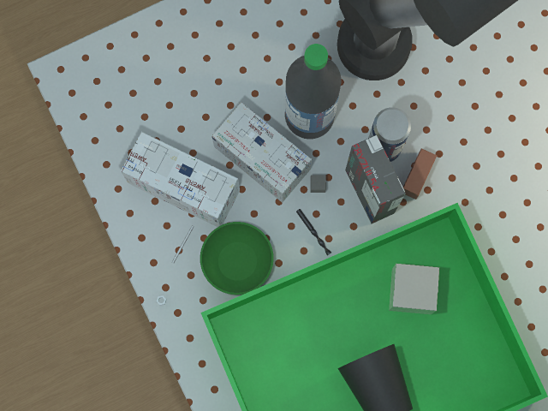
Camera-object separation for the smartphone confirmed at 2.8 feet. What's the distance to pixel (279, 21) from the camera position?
Roughly 6.1 feet.
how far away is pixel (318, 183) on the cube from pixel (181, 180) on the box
It comes to 0.7 feet.
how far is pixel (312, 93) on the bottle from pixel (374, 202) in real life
I get 0.6 feet.
